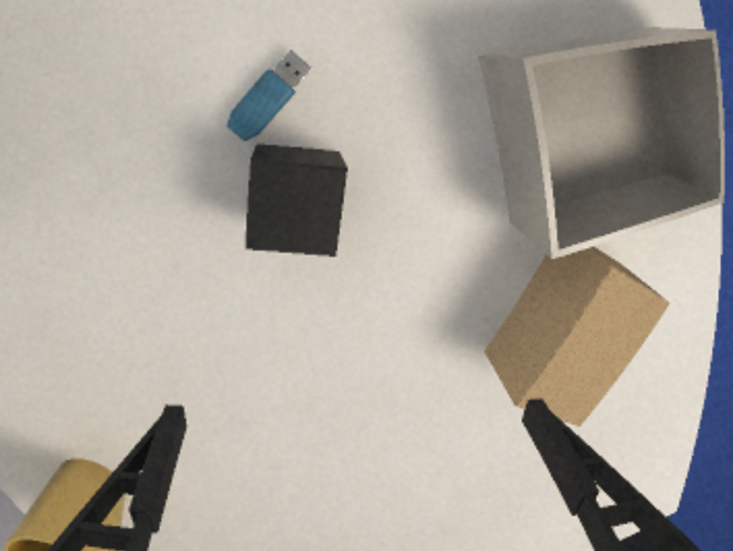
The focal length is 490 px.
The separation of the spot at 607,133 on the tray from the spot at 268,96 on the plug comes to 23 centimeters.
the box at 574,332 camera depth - 29 centimeters
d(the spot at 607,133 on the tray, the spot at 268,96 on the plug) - 23 centimeters
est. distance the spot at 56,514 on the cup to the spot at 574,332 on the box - 41 centimeters
